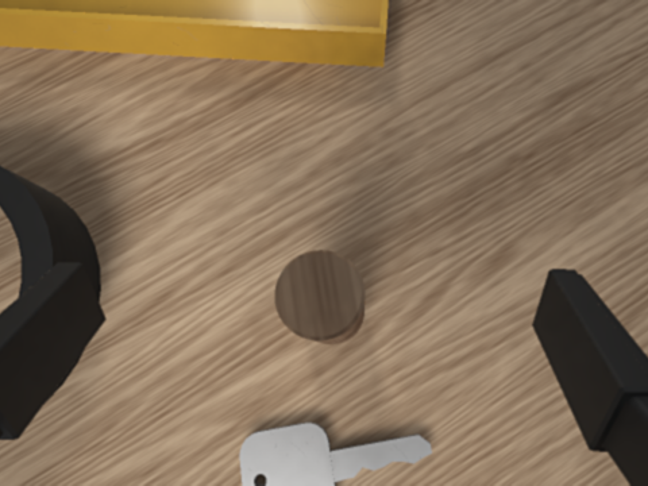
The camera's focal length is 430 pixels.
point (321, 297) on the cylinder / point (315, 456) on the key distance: 6.1 centimeters
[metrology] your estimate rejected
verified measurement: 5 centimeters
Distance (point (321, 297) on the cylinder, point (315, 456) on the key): 5 centimeters
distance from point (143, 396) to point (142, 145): 7.5 centimeters
